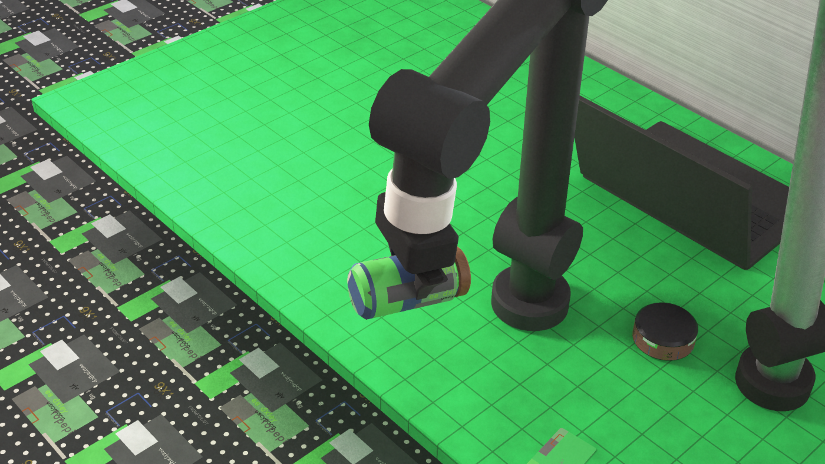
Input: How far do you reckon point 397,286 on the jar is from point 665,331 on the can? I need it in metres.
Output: roughly 0.46 m
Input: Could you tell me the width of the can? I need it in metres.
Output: roughly 0.08 m
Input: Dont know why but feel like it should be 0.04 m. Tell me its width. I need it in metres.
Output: roughly 0.08 m
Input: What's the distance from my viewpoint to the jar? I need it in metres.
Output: roughly 1.23 m
